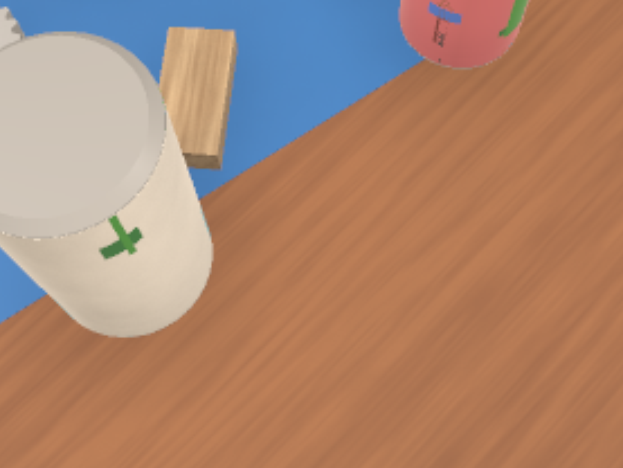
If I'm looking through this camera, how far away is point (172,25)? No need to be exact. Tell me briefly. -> Approximately 41cm.
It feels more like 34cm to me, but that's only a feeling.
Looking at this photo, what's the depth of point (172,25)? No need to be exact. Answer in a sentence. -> It's about 41cm away.
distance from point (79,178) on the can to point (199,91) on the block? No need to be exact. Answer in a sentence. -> They're about 14cm apart.
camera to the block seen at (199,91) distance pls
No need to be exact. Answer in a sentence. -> That's 38cm.
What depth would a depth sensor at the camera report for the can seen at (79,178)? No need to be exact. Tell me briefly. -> 25cm or so.
